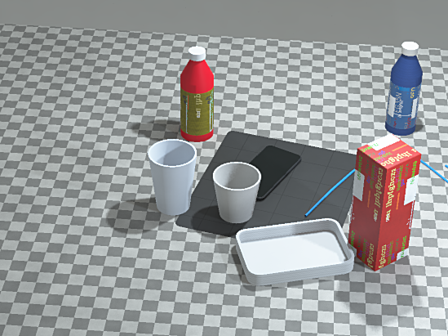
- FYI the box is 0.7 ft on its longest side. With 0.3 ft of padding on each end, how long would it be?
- 1.3 ft
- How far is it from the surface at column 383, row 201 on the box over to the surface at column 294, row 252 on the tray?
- 0.6 ft
